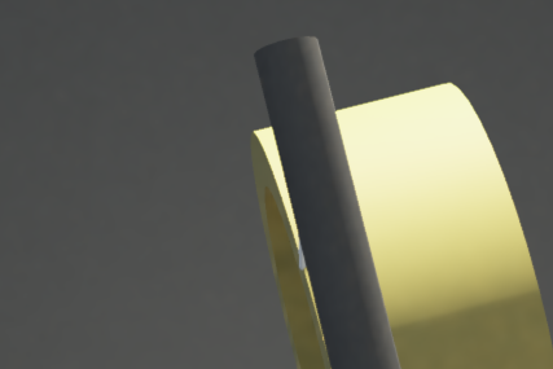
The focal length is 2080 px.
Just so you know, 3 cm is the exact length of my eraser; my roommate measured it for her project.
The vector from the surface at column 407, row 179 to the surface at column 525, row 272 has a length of 3 cm.
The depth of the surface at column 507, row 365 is 45 cm.
